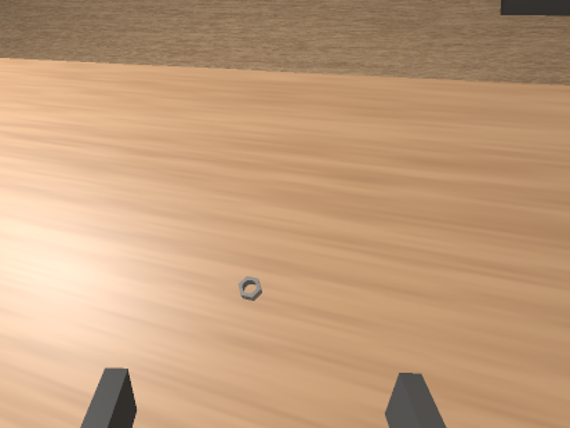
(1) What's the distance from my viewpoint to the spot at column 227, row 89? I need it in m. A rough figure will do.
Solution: 0.25 meters.
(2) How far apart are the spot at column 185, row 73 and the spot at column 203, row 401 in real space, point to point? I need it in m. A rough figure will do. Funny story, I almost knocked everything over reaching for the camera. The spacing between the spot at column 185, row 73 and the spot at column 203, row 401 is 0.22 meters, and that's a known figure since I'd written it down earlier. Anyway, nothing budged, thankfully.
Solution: 0.22 meters.
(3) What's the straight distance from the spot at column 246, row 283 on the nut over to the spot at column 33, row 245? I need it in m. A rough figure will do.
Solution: 0.13 meters.
